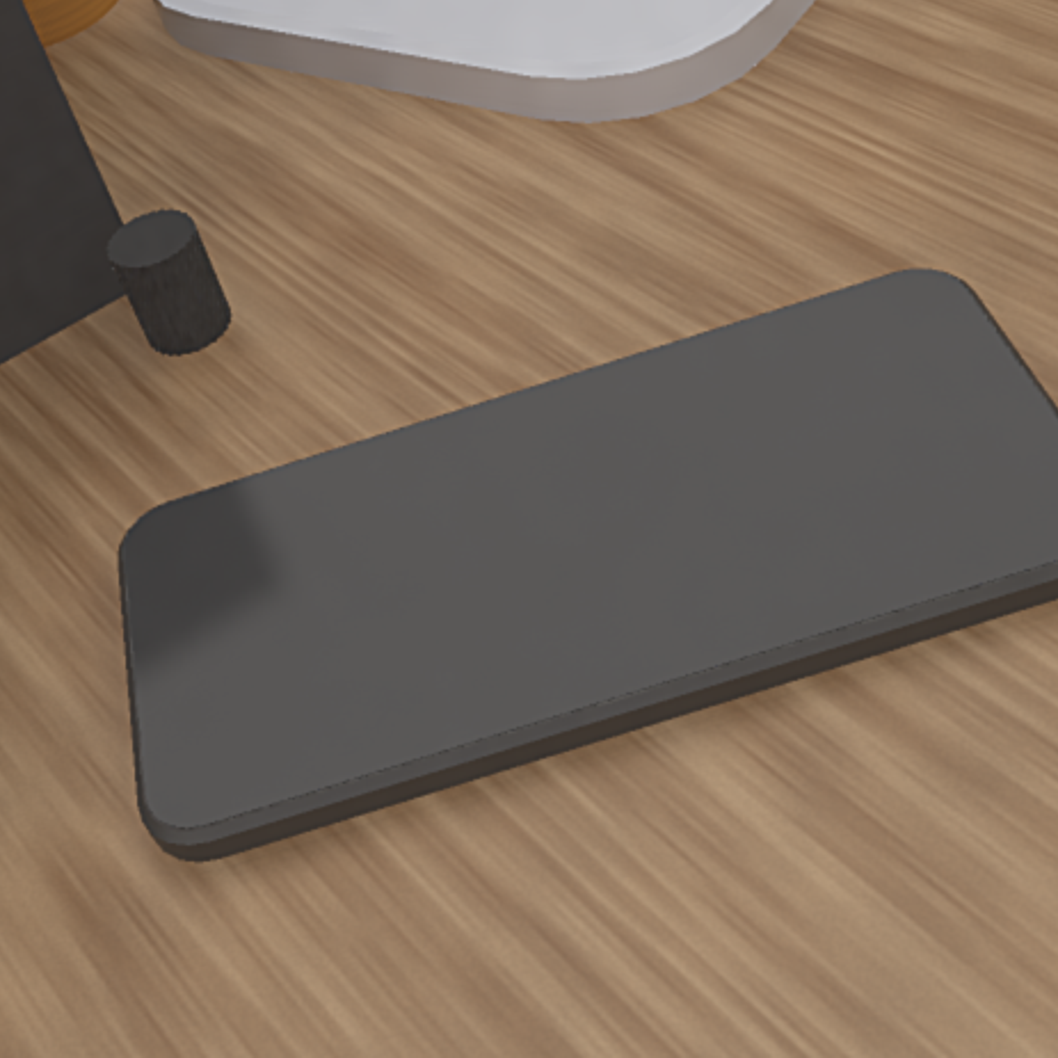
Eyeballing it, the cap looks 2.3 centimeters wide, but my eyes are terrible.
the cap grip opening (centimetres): 1.8
